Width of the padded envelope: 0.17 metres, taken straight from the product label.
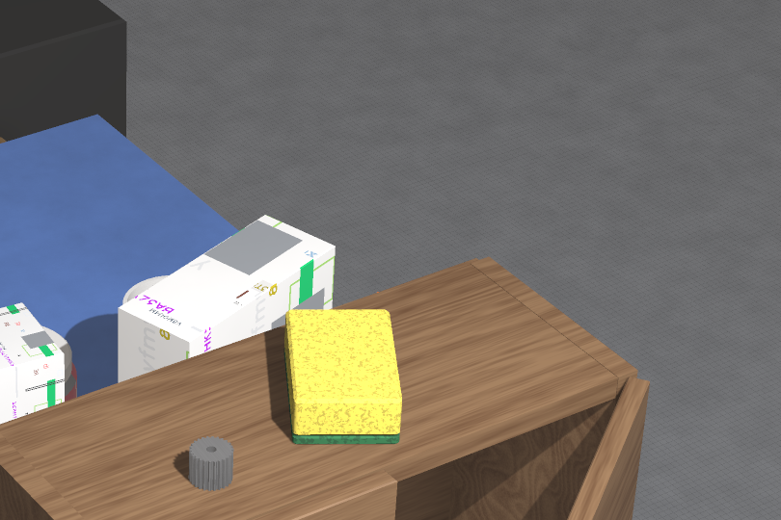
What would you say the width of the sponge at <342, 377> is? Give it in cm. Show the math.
Distance ≈ 180.9 cm
Edges: (286, 377), (398, 377)
Span in pixels = 398 - 286 = 112 px
Focal length ≈ 2980 px
True span = distance × span in pixels / focal length = 180.9 × 112 / 2980 = 6.8 cm
